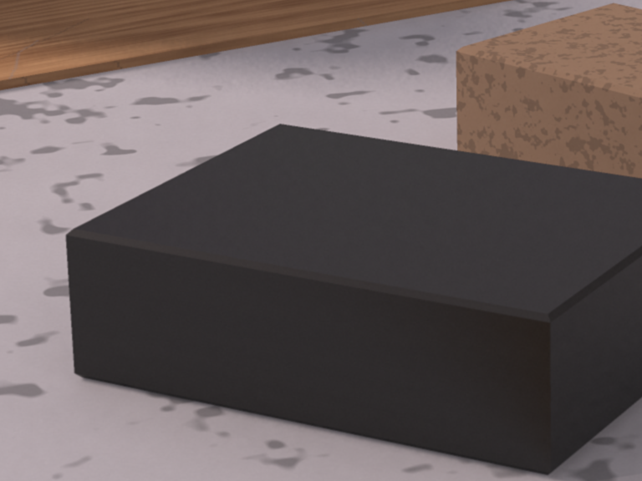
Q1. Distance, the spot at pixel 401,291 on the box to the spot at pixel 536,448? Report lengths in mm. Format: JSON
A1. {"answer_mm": 27}

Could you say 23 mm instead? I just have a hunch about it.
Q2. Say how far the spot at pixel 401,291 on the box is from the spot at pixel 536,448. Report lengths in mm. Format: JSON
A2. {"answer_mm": 27}

